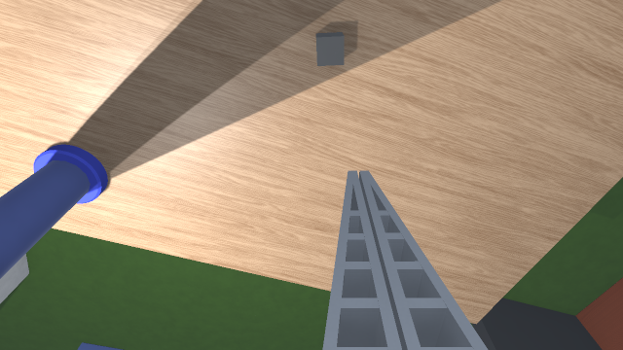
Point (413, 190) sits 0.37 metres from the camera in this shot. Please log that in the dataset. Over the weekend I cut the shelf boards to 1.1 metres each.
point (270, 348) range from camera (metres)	1.53
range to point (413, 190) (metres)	0.37
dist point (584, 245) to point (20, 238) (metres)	1.56
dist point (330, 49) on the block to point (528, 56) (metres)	0.18
